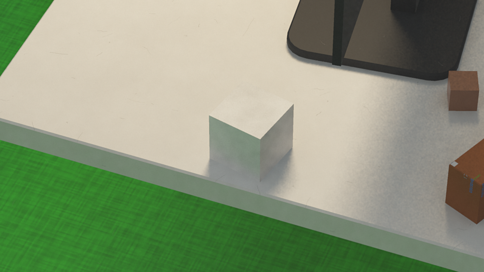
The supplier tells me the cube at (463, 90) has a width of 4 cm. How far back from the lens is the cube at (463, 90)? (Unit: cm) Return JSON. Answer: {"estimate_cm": 257}
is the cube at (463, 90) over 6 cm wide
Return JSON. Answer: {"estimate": false}
